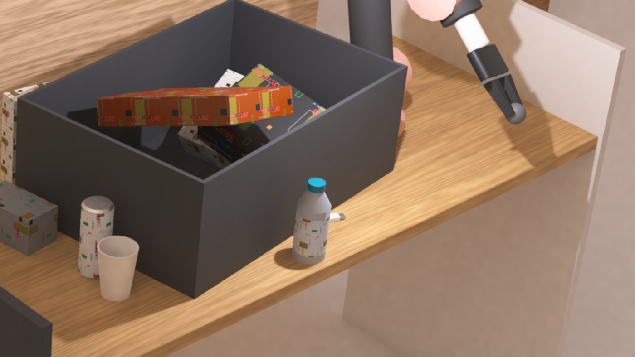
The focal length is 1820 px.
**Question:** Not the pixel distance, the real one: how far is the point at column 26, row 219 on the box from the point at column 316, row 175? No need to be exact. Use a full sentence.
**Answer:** The segment joining the point at column 26, row 219 on the box and the point at column 316, row 175 has a length of 51 centimeters.

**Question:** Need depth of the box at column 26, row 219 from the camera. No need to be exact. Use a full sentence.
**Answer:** The camera is separated from the box at column 26, row 219 by 301 centimeters.

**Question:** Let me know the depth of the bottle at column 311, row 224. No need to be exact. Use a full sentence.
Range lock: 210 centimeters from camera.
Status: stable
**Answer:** The camera is separated from the bottle at column 311, row 224 by 210 centimeters.

